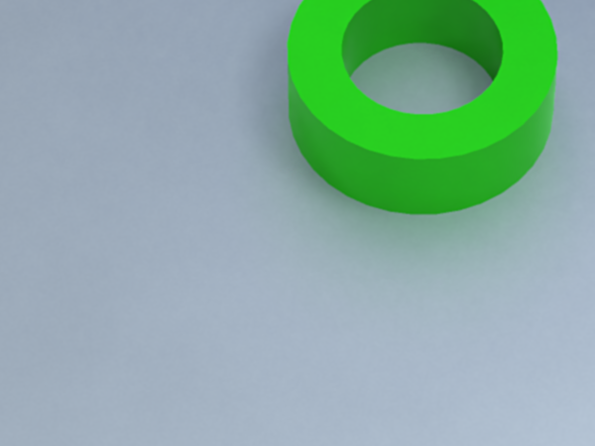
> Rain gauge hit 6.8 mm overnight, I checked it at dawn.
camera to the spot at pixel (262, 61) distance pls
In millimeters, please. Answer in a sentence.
The camera depth at the spot at pixel (262, 61) is 760 mm.
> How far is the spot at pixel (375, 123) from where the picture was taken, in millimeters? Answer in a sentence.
Along the camera's viewing axis, the spot at pixel (375, 123) is 727 mm out.
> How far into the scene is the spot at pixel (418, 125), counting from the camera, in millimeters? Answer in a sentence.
Along the camera's viewing axis, the spot at pixel (418, 125) is 727 mm out.
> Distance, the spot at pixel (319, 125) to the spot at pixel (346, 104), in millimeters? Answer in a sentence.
Measured in 3D, the distance from the spot at pixel (319, 125) to the spot at pixel (346, 104) is 7 mm.
